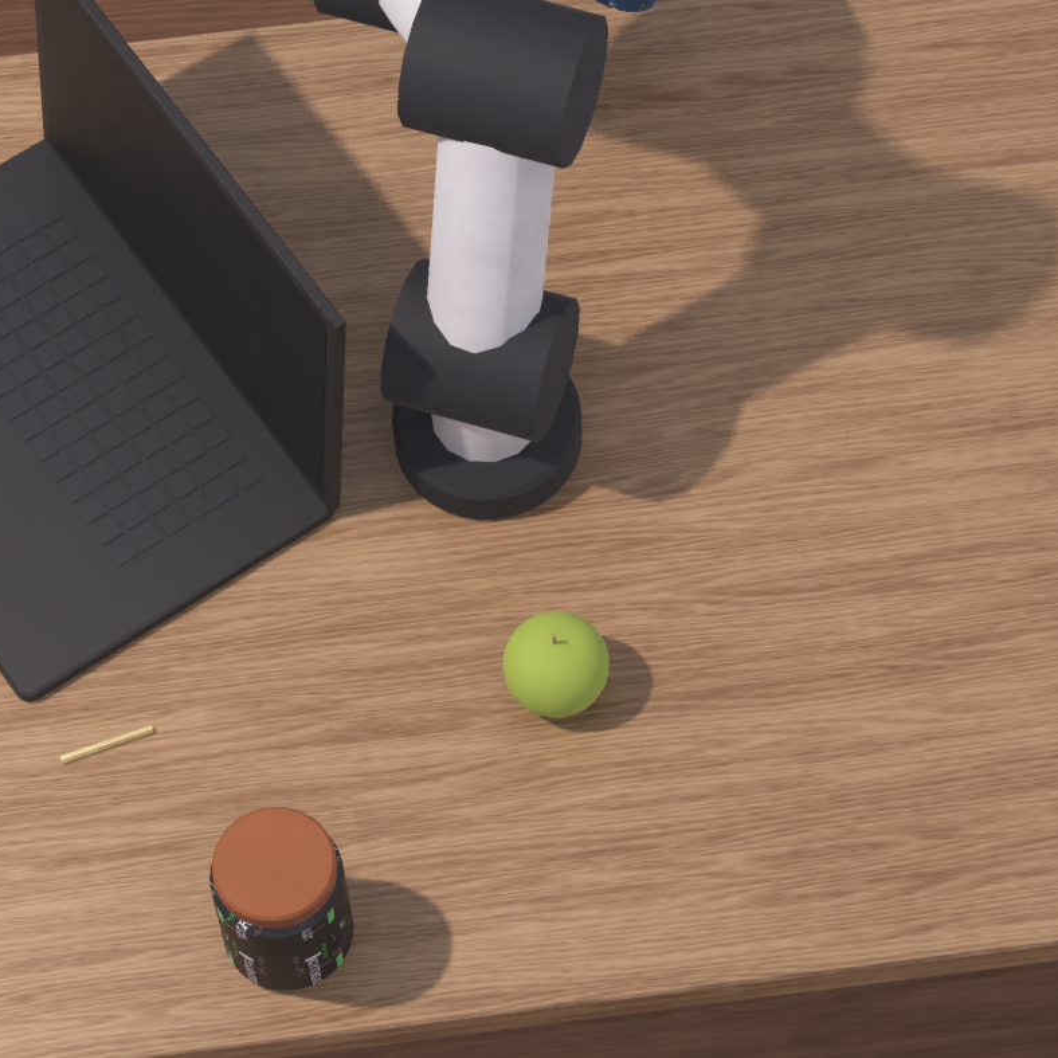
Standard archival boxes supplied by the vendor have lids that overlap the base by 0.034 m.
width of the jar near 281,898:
0.08 m.
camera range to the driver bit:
2.8 m.
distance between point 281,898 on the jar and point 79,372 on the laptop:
0.46 m.
